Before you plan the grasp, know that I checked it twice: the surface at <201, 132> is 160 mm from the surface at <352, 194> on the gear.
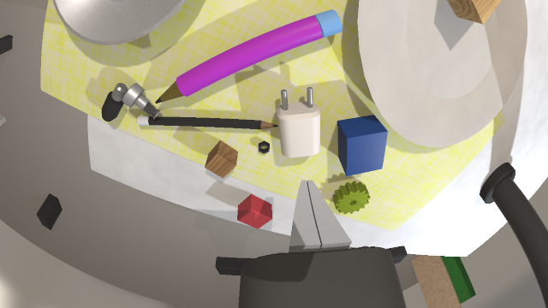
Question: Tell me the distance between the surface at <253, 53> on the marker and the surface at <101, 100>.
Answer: 145 mm

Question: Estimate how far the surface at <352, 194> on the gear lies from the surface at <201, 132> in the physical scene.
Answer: 160 mm

